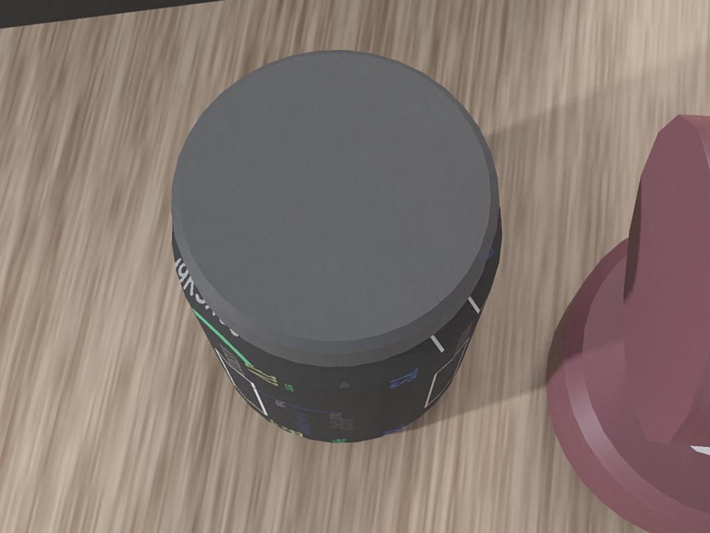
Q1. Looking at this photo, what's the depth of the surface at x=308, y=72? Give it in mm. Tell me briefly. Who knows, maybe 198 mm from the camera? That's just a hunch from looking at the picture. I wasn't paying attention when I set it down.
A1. Approximately 219 mm.

